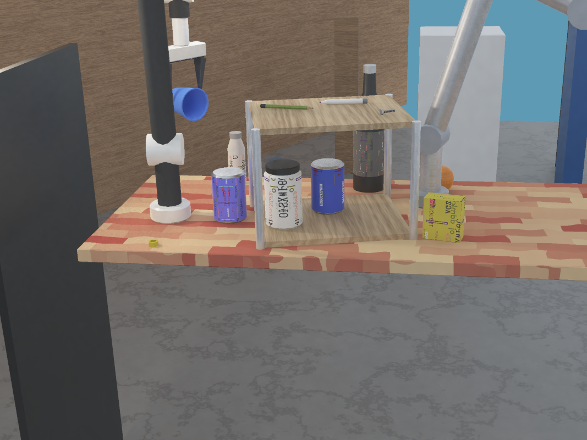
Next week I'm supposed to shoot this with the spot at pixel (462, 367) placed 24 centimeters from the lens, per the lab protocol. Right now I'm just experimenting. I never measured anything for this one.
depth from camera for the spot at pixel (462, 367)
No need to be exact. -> It's about 289 centimeters away.
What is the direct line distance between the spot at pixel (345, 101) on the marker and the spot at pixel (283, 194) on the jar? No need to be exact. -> Estimated: 25 centimeters.
